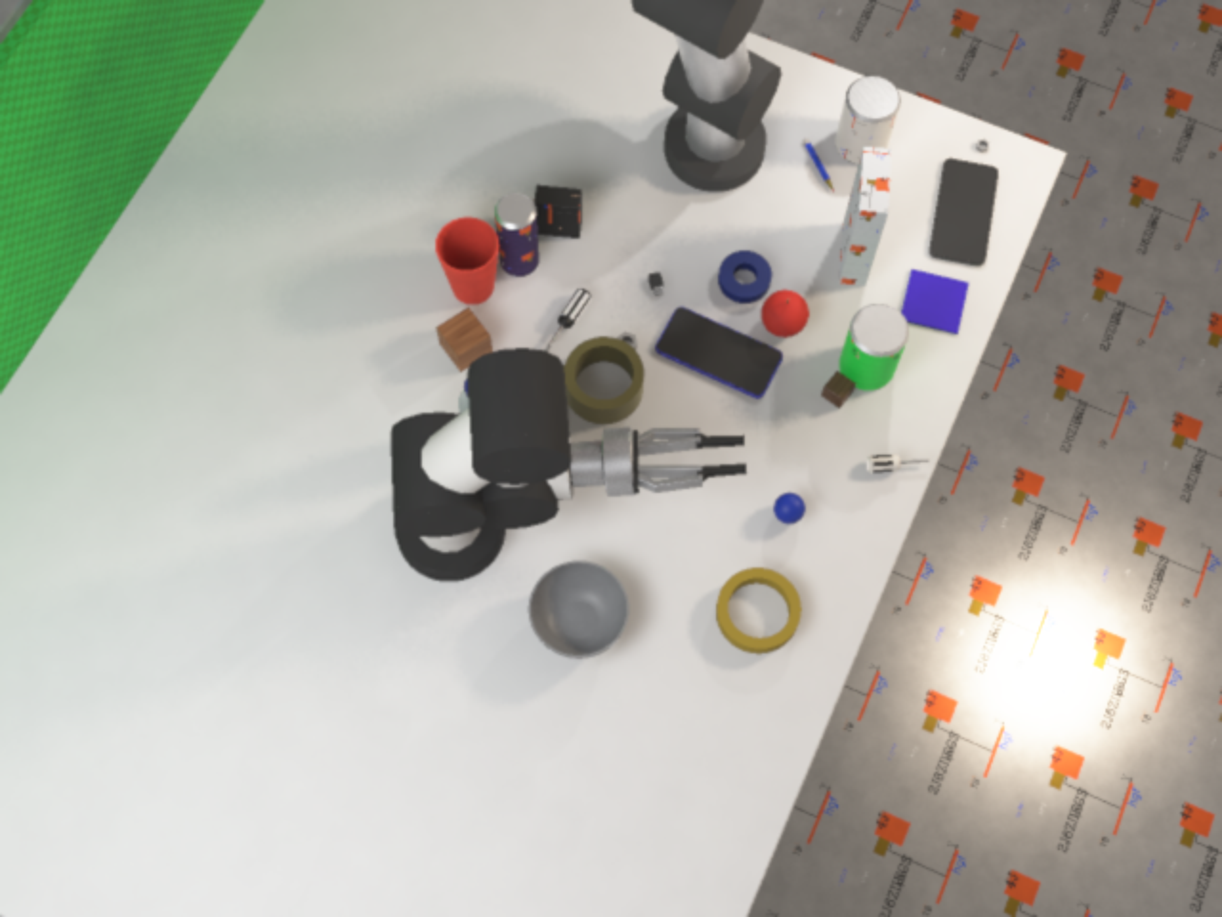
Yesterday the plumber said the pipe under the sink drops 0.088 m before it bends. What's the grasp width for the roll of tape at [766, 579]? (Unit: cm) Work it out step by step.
Depth ≈ 196.4 cm
Opposite edges: (716, 610), (800, 610)
Apparent span = 800 - 716 = 84 px
Focal length ≈ 1610 px
Actual span = depth · apparent span / focal length = 196.4 · 84 / 1610 = 10.2 cm
